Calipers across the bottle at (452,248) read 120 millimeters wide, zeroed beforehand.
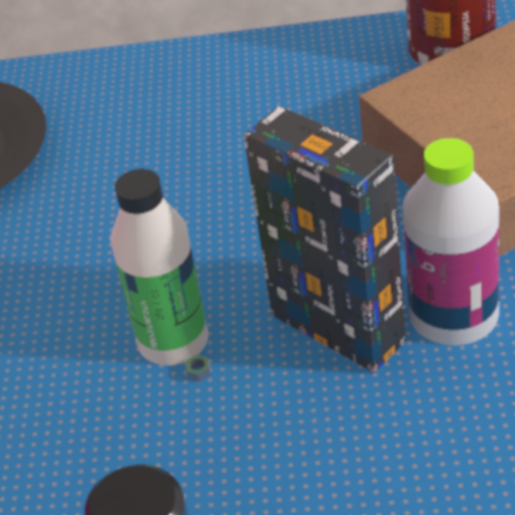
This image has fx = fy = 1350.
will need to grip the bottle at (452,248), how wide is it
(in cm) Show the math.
True span ≈ 12.0 cm (from the question)
There's nothing to calculate: the width is 12.0 cm.
